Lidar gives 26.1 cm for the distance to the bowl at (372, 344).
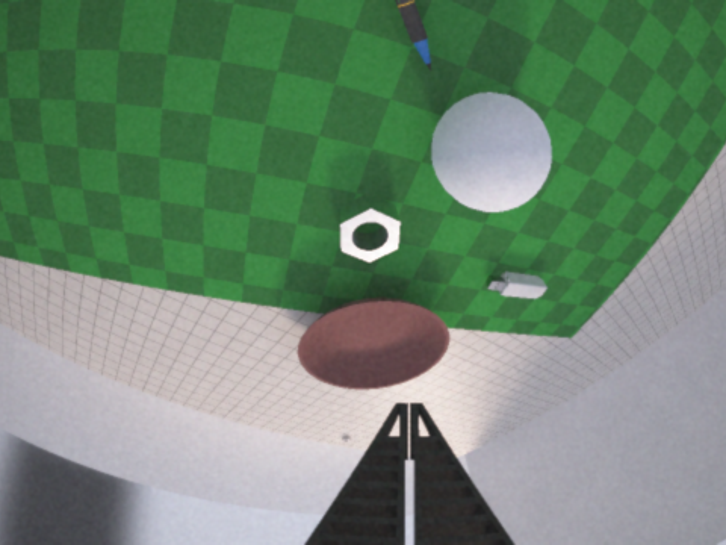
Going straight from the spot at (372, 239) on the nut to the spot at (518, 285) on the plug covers 10.1 cm.
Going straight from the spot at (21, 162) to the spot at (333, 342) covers 23.5 cm.
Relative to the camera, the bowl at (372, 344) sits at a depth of 26.1 cm.
